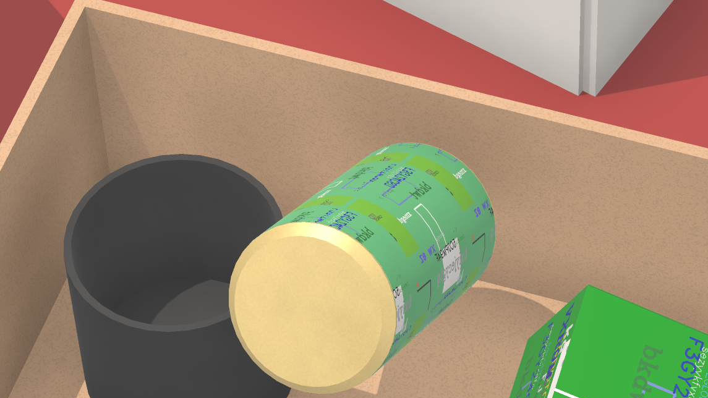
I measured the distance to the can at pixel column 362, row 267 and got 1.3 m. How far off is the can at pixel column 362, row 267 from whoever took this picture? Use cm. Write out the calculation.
Depth = 130.0 cm, as given
So the depth is 130.0 cm.
